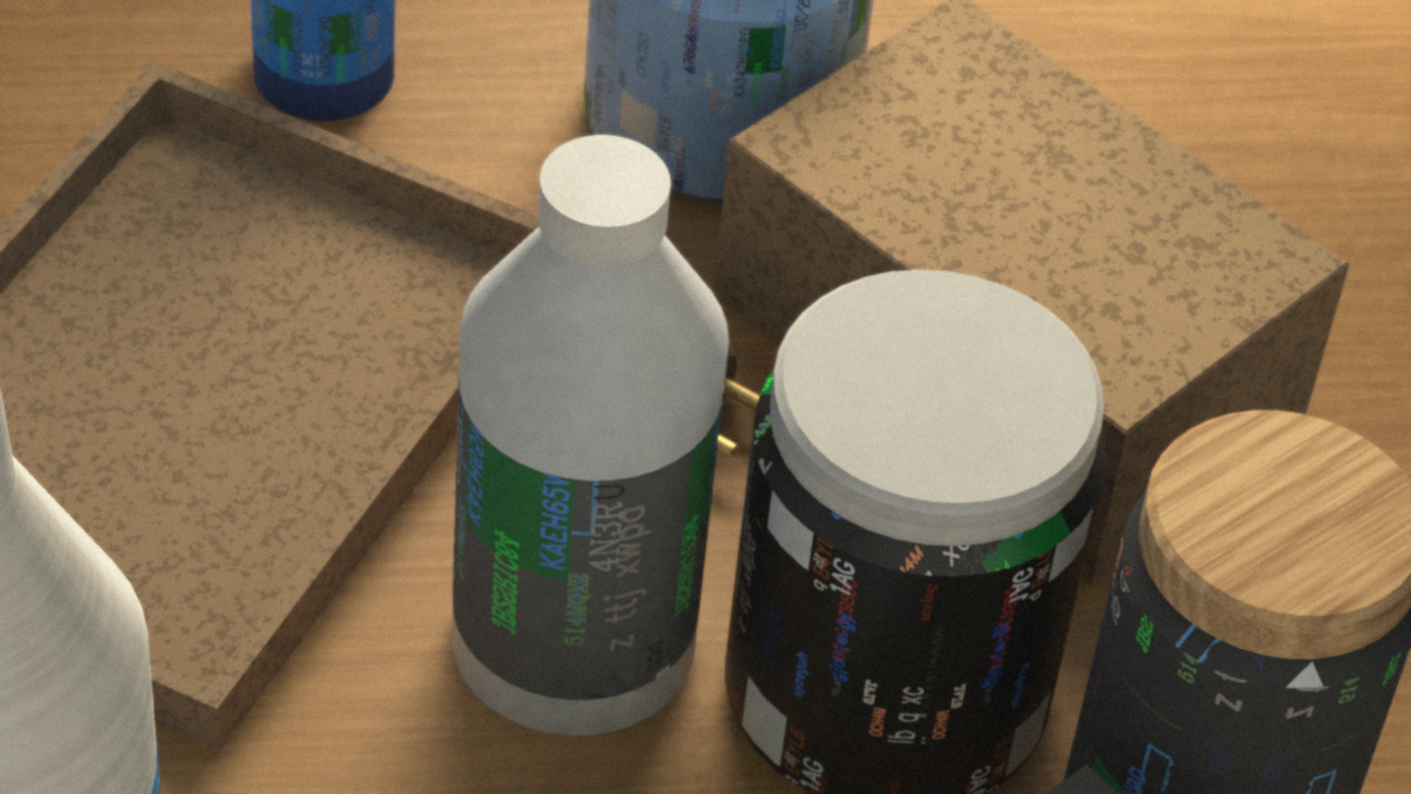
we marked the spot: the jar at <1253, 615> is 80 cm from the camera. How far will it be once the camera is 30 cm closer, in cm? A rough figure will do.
50 cm

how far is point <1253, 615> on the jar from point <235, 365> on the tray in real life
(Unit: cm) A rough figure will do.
around 33 cm

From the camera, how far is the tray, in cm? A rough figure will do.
around 100 cm

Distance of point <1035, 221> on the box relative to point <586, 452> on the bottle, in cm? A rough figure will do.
around 19 cm

